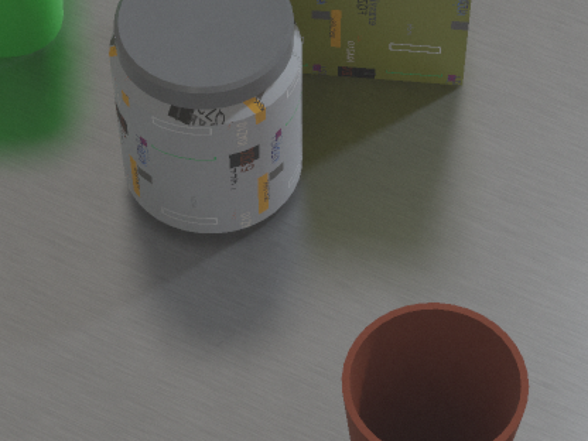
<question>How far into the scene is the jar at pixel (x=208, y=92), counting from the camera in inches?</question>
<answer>34.2 in.</answer>
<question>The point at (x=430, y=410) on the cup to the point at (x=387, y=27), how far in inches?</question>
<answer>8.2 in.</answer>
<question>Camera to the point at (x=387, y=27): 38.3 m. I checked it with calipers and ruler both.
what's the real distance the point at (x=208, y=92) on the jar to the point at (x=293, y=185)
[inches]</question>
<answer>4.1 in.</answer>
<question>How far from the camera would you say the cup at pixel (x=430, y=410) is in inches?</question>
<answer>33.7 in.</answer>
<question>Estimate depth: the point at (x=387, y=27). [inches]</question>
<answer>About 38.3 in, going by the photo. Is 38.3 m a typo?</answer>
